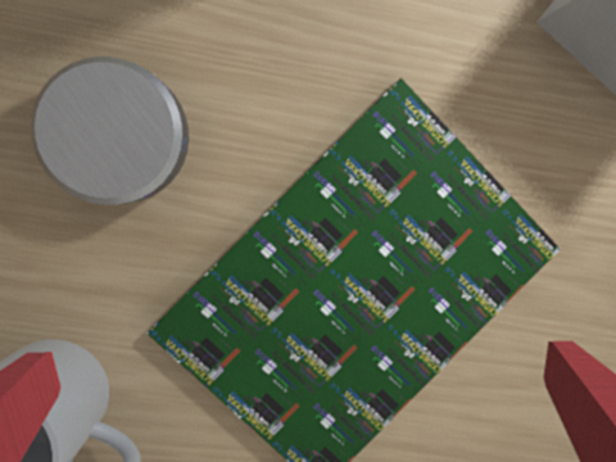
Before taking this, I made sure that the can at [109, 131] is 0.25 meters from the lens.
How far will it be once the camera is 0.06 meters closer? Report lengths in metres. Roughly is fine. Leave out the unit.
0.19
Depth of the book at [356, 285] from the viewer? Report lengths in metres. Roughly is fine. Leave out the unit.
0.28
